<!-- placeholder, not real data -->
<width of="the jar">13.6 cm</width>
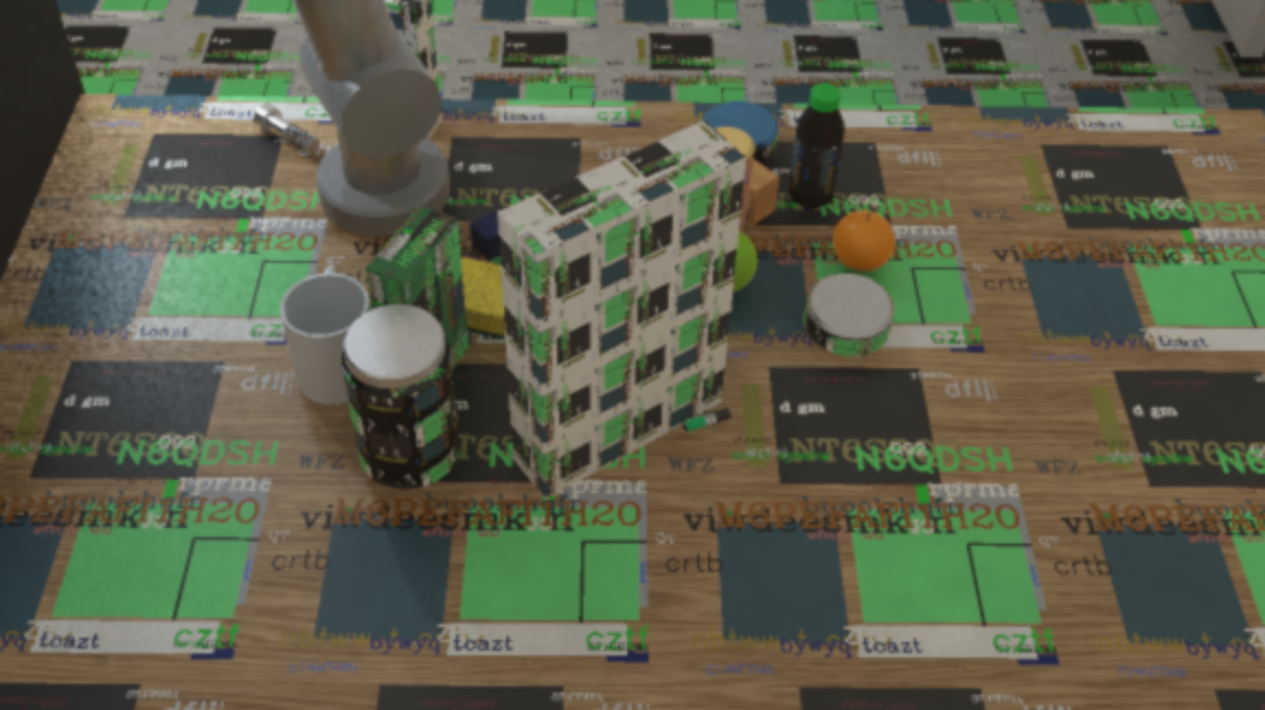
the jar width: 8.6 cm
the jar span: 16.6 cm
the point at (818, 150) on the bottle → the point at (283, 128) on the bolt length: 58.2 cm
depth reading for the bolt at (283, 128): 156 cm
